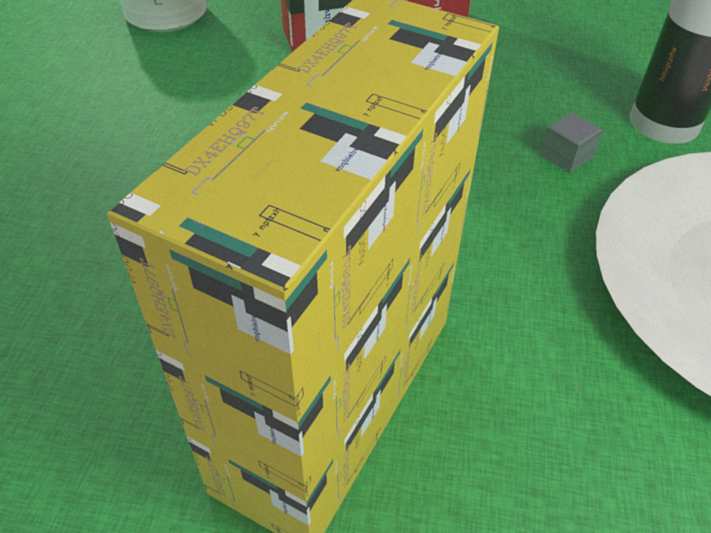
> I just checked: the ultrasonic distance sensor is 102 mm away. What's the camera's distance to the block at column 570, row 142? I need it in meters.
Somewhere near 0.506 m.
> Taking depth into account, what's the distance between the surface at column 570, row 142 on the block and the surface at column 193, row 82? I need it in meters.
I'd say 0.323 m.
